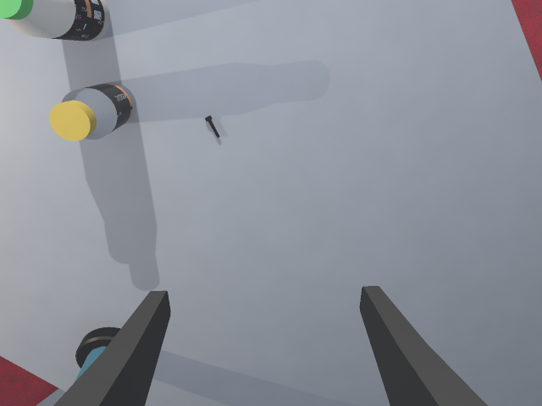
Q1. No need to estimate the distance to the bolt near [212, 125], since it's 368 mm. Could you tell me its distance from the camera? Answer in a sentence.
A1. The depth is 368 mm.

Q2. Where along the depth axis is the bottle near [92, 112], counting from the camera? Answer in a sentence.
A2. The camera is 268 mm from the bottle near [92, 112].

